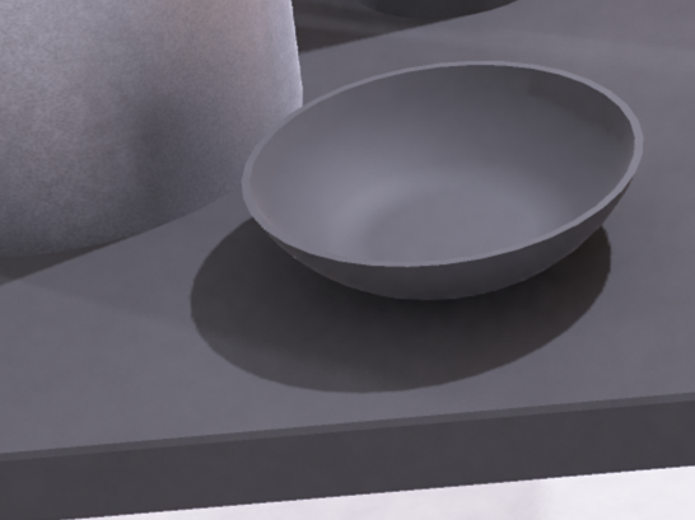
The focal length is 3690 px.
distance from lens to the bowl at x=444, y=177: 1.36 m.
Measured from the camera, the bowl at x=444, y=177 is 1.36 m away.
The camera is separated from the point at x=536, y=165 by 1.35 m.
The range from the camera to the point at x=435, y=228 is 1.33 m.
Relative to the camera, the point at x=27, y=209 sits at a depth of 1.35 m.
